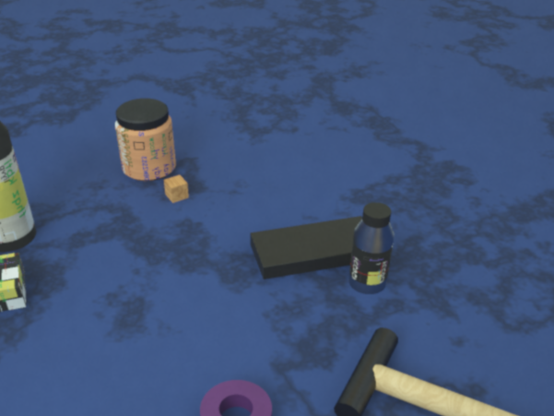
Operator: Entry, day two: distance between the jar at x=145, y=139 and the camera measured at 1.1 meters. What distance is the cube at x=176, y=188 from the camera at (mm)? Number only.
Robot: 1091
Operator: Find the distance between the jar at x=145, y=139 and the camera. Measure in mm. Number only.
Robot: 1100
